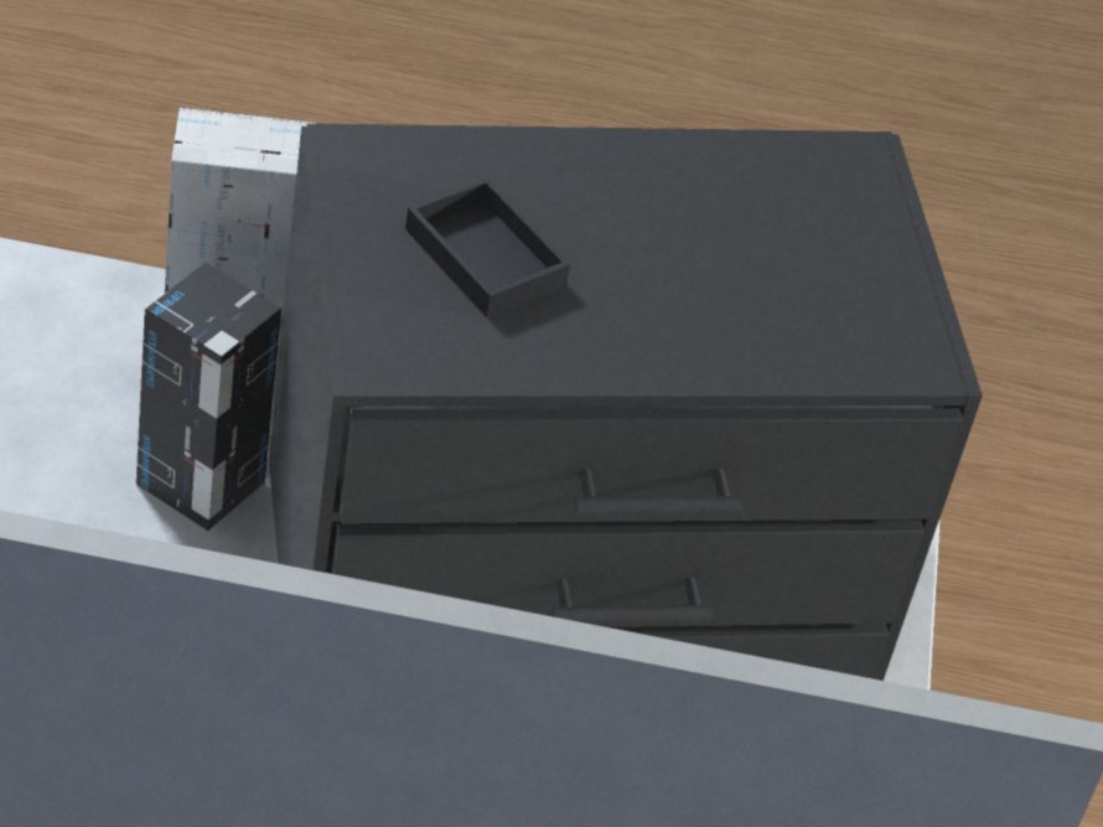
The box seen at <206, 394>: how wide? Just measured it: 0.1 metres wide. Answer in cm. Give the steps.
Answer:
Actual size: about 10.0 cm (as stated)
So the width is 10.0 cm.
